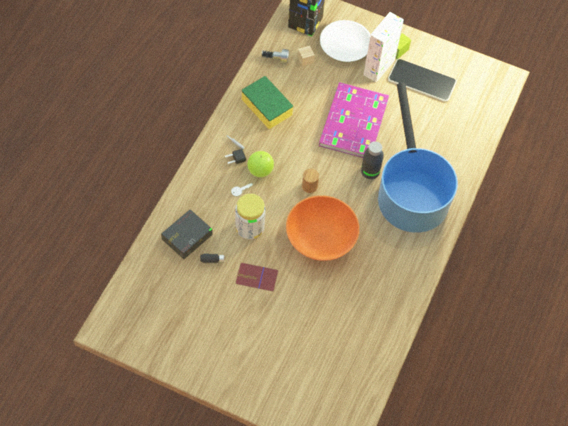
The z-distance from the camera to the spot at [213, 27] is 12 feet.
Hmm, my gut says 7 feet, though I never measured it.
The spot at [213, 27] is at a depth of 12 feet.
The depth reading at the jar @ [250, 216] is 7.5 feet.
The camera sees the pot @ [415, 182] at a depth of 8 feet.
